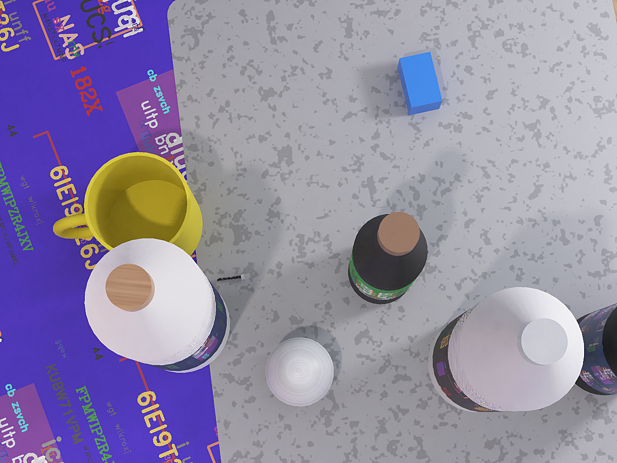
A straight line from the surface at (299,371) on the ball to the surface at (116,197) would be 24.1cm long.
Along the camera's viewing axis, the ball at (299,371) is 98.2cm out.
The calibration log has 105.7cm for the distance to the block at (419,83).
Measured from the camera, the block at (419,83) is 105.7cm away.
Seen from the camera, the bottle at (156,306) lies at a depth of 77cm.
